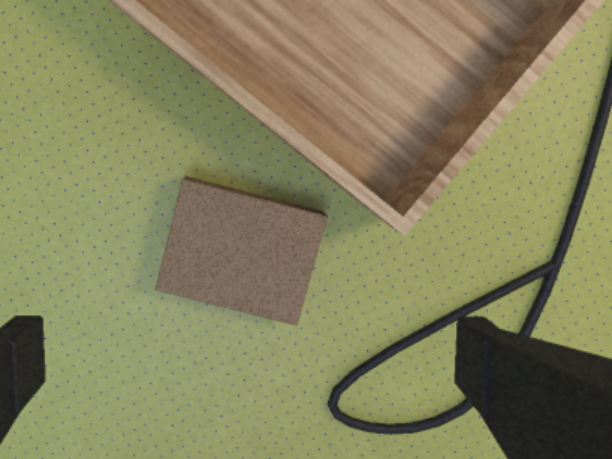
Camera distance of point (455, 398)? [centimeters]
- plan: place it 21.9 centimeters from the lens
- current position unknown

about 38.5 centimeters

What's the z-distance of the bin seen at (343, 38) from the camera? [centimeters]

about 32.5 centimeters

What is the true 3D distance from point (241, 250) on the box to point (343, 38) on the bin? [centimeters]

about 15.3 centimeters

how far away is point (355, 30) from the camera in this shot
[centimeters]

about 32.5 centimeters

